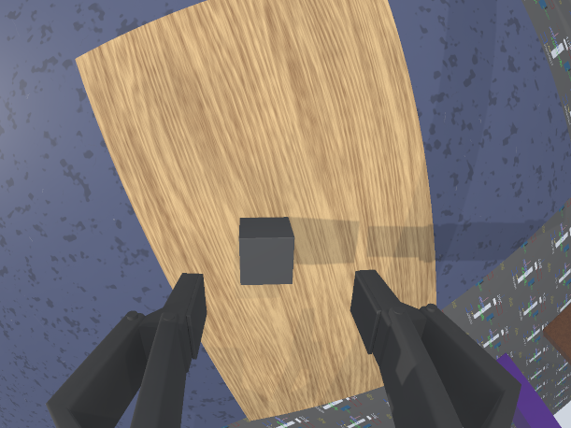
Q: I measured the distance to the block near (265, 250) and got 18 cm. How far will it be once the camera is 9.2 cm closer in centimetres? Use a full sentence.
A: That comes to 8.8 cm.
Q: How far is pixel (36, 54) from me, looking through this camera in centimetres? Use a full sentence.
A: Along the camera's viewing axis, pixel (36, 54) is 14.8 cm out.
